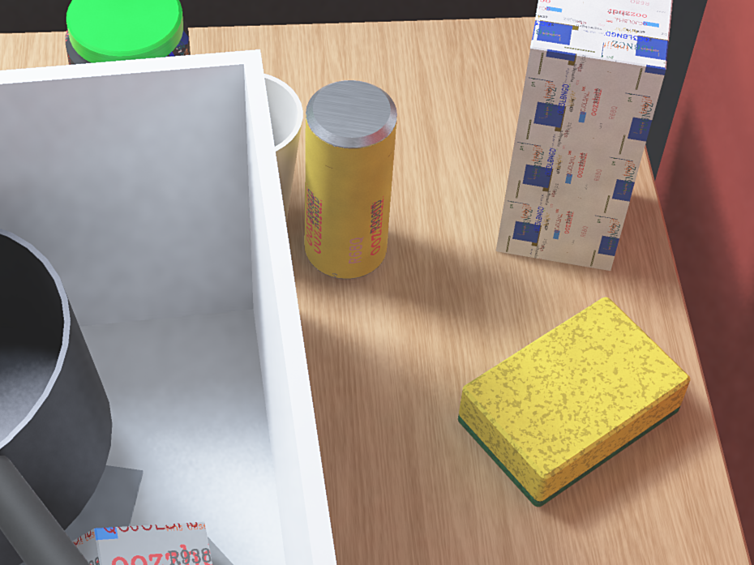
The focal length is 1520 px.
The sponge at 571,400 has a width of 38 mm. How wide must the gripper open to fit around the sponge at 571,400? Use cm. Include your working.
Physical span ≈ 3.8 cm (your figure)
No estimate is needed, so the answer is 3.8 cm.
